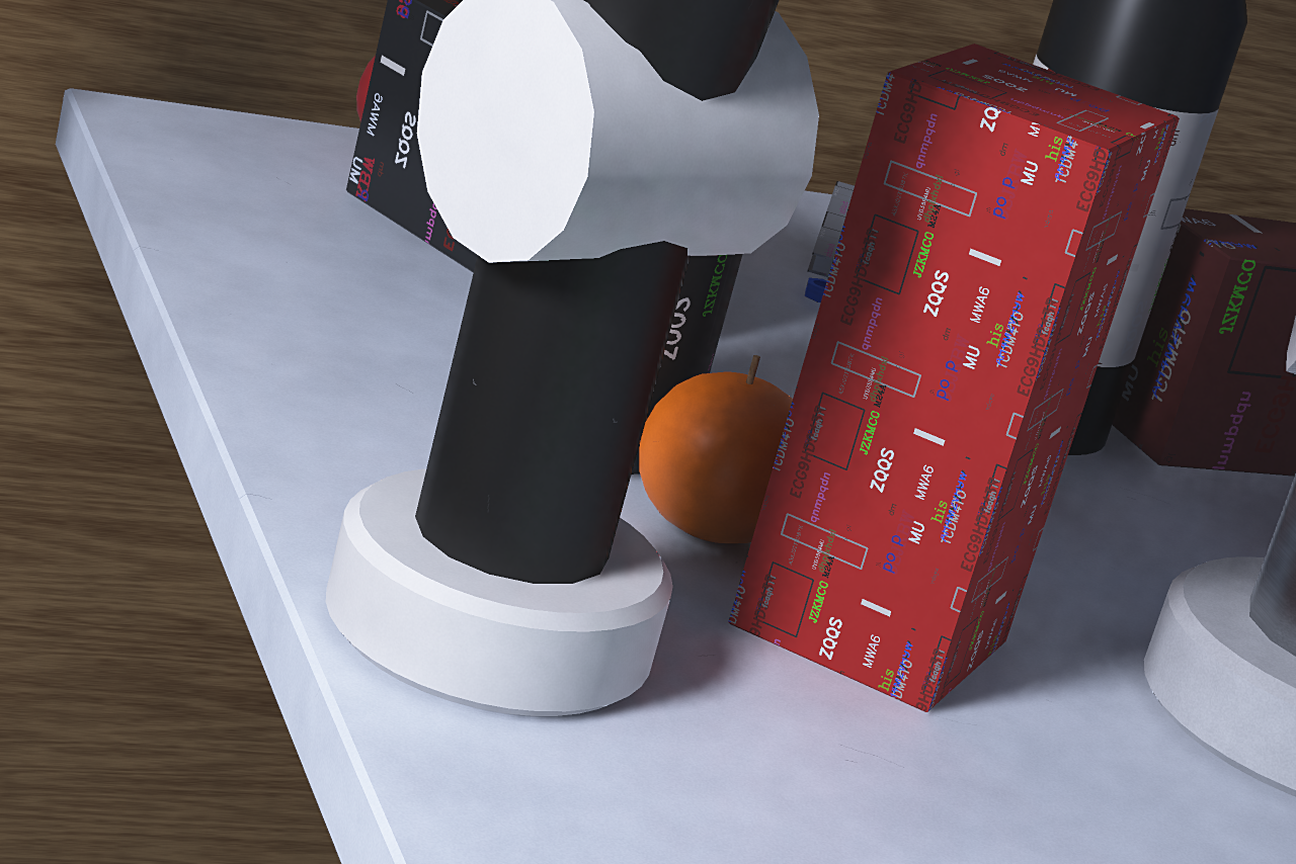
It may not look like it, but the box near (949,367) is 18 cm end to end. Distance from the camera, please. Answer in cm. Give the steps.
Actual span ≈ 18.0 cm (your figure)
Edges: (841, 674), (1042, 68)
Span in the image = sqrt((1042 - 841)^2 + (674 - 68)^2) = 638 px
Focal length ≈ 2790 px
Distance from the camera = focal length * actual span / span in the image = 2790 * 18.0 / 638 = 78.7 cm
